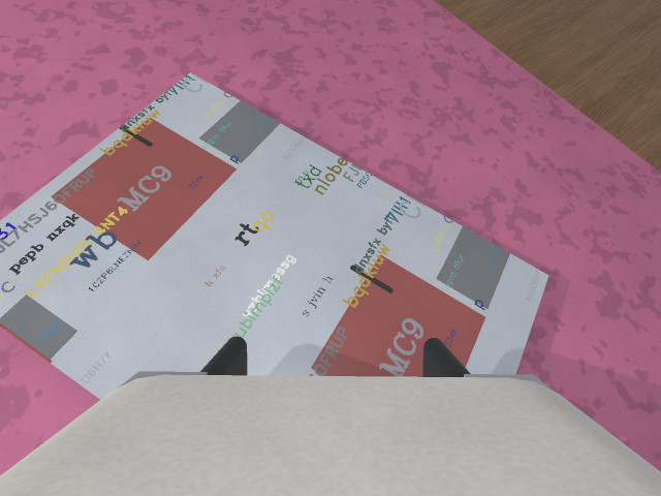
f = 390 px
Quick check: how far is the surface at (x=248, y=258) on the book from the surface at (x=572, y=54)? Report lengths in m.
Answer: 1.91 meters
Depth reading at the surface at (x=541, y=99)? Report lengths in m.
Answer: 0.262 meters
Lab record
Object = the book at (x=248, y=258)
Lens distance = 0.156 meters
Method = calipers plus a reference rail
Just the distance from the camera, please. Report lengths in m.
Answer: 0.156 meters
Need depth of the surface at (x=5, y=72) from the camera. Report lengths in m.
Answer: 0.194 meters
